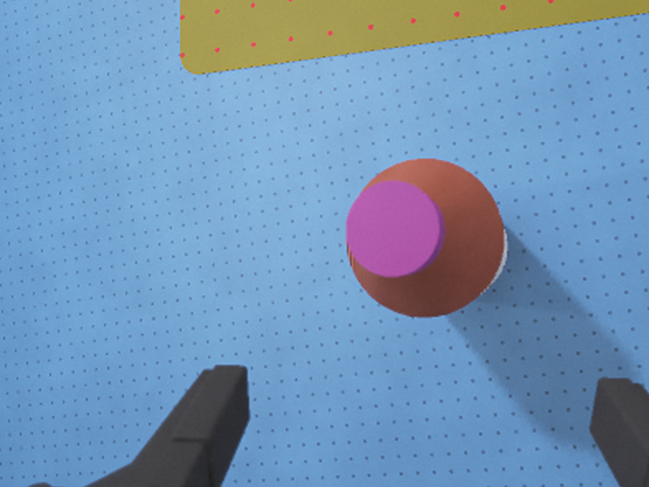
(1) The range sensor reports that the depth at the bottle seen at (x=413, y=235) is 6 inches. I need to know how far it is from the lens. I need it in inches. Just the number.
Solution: 6
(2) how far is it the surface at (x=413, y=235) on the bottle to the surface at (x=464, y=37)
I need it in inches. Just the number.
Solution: 8.8
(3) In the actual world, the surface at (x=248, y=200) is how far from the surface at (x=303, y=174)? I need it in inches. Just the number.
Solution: 1.8
